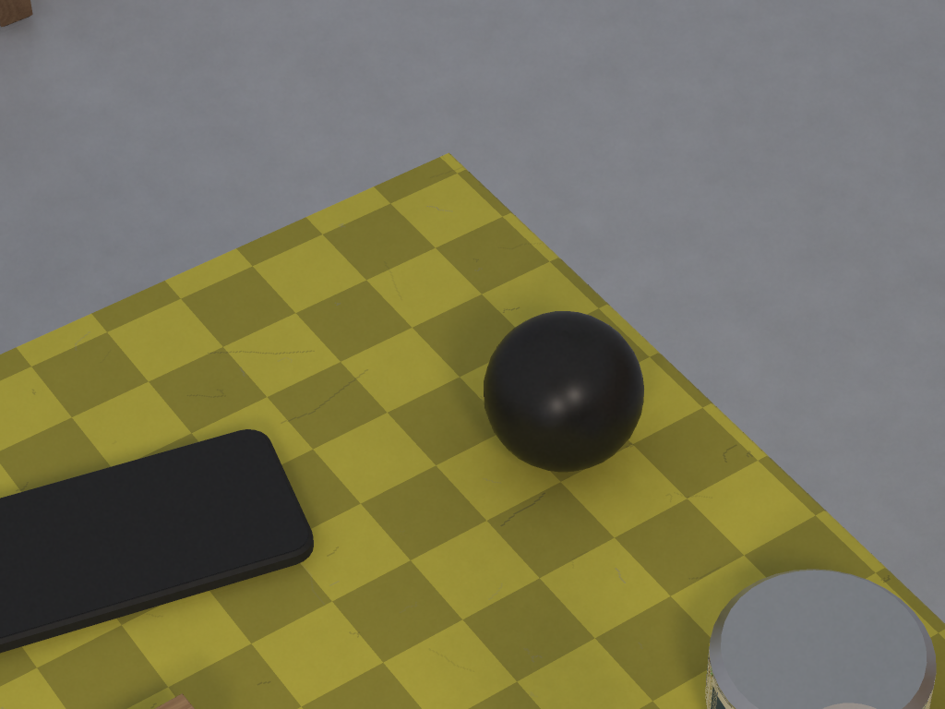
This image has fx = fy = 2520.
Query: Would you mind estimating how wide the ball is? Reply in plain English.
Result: The physical width of the ball comes out to 6.5 centimetres.
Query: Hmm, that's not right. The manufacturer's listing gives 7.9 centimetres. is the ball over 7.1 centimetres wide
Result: yes
